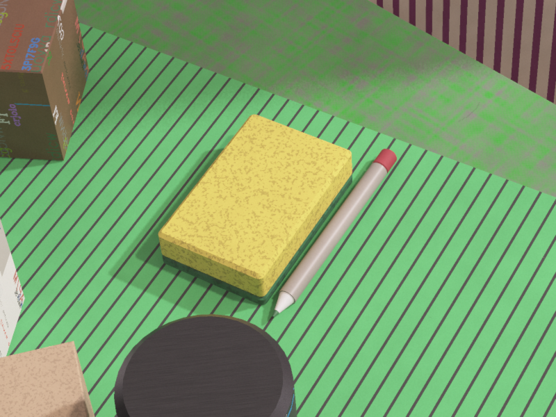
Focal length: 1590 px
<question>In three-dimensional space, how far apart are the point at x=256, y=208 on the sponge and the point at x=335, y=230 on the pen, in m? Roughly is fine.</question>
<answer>Roughly 0.04 meters.</answer>
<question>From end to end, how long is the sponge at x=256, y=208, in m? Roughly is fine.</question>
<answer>About 0.1 meters, I think.</answer>
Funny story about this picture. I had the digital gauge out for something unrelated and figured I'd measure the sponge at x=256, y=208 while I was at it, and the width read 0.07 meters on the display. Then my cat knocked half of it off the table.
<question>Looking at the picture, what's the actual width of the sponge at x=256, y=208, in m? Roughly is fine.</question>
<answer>0.07 meters wide.</answer>
